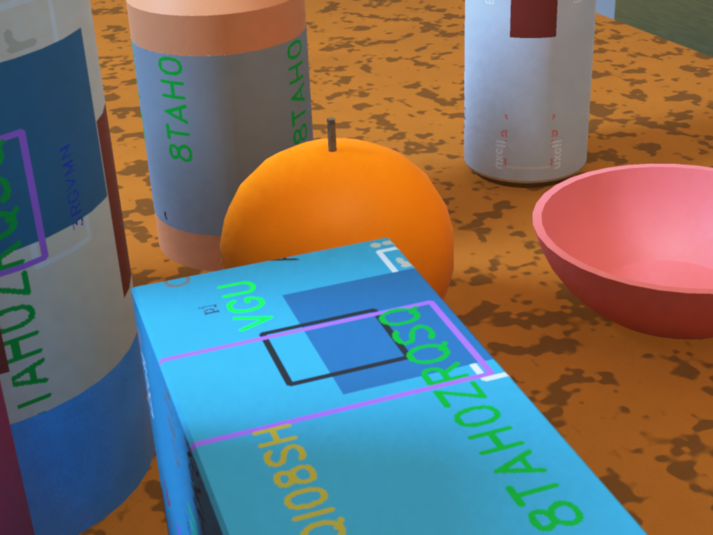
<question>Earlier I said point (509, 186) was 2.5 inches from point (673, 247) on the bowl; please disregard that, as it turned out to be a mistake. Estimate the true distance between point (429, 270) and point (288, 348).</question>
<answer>4.5 inches</answer>
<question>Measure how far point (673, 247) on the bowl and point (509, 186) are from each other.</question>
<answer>3.5 inches</answer>
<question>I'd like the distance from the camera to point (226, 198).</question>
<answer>15.9 inches</answer>
